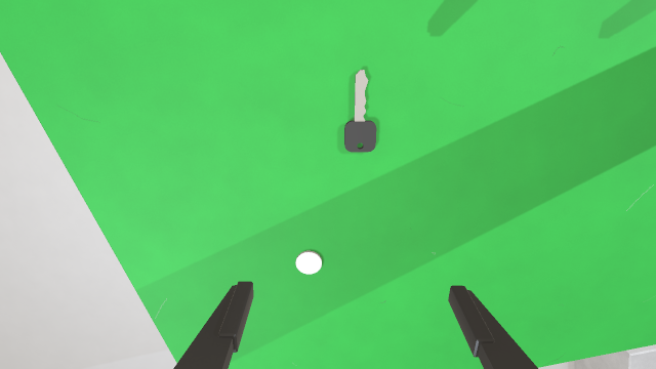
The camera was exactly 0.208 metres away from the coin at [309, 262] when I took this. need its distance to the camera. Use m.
The camera is 0.208m from the coin at [309, 262].
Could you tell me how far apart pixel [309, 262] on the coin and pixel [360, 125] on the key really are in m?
It comes to 0.084m.
